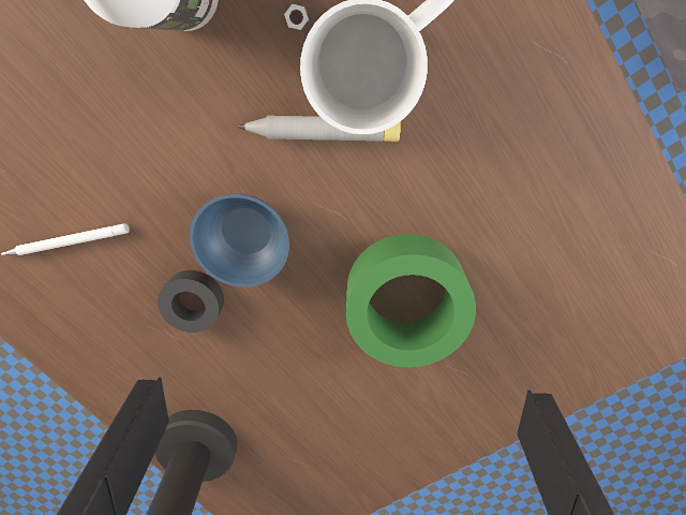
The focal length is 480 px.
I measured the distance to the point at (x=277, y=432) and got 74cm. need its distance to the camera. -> 74cm
